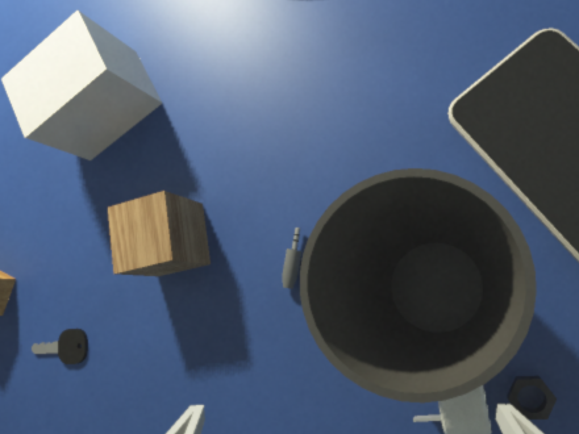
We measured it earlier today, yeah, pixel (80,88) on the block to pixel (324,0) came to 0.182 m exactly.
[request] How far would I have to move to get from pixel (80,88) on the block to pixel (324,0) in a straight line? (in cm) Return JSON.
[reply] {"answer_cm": 18.2}
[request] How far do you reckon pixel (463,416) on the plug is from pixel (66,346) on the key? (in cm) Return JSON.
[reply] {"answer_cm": 30.1}
